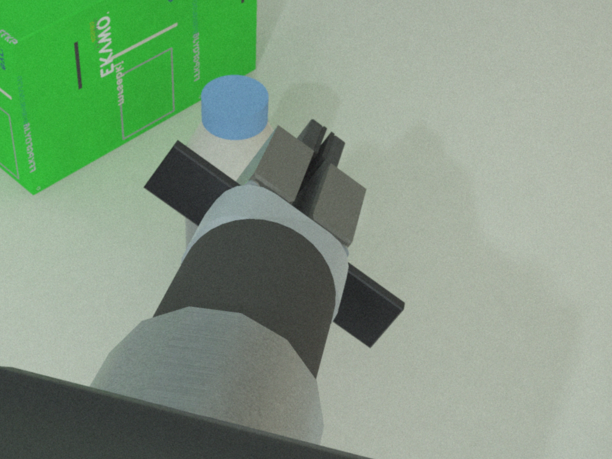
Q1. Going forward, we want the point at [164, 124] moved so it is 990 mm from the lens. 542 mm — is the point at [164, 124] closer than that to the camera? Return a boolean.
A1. False

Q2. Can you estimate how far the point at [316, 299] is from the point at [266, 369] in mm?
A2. 62

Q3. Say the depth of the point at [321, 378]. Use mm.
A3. 631

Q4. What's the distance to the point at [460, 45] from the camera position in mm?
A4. 820

